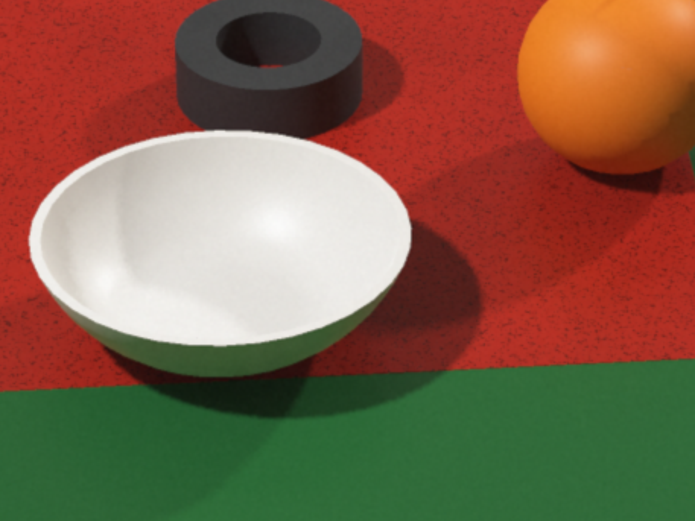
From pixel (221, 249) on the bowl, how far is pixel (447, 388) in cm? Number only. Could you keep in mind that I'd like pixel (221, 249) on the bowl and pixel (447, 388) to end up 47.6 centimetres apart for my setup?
8.8
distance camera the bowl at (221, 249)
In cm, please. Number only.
124.9
